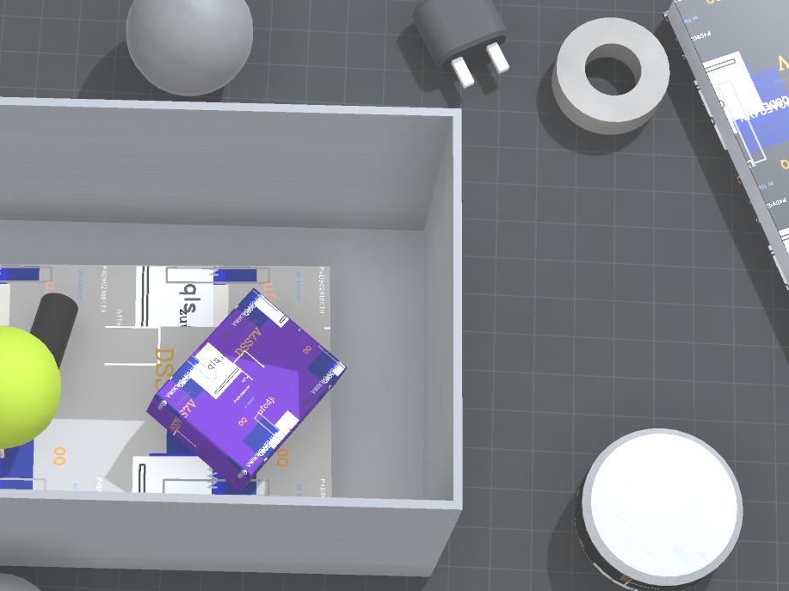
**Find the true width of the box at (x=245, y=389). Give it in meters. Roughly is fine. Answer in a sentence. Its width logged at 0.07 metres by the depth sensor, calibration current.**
It's 0.07 metres, as stated.

